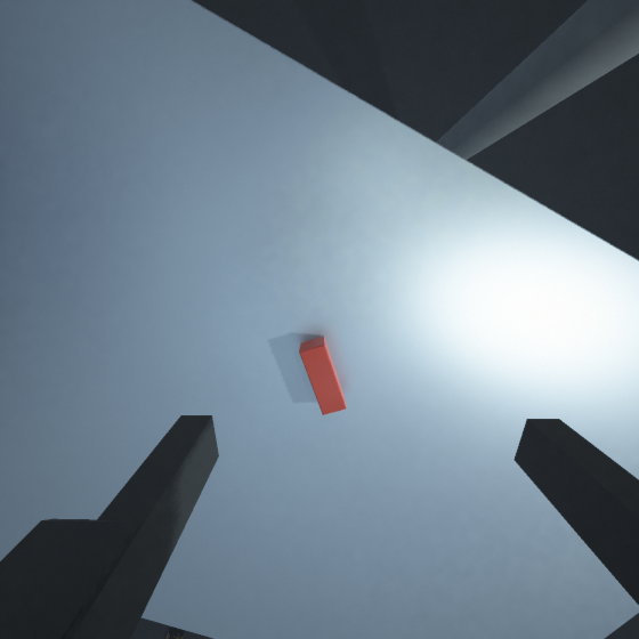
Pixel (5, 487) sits 37 cm from the camera.
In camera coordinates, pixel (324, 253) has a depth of 27 cm.
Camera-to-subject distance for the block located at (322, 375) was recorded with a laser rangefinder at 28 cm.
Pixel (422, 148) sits 24 cm from the camera.
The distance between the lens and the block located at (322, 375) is 28 cm.
